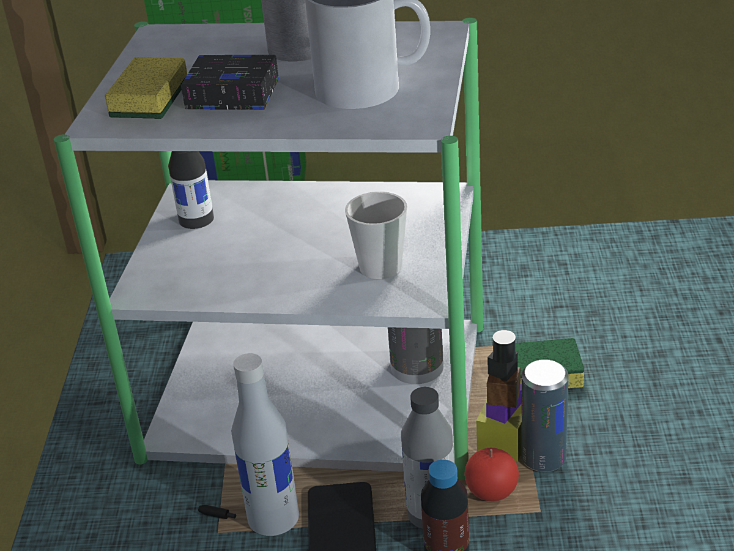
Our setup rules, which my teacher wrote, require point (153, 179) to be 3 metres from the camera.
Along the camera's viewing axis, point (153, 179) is 3.92 metres out.
